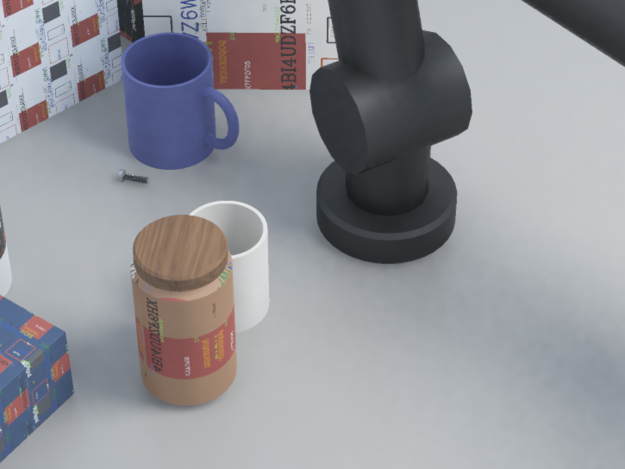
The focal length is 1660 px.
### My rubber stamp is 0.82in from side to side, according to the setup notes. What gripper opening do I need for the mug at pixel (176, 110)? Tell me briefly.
4in, roughly.

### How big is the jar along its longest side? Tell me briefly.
6in end to end.

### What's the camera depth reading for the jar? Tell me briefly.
Approximately 47in.

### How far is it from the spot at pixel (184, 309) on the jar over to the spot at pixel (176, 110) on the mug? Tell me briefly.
Close to 11in.

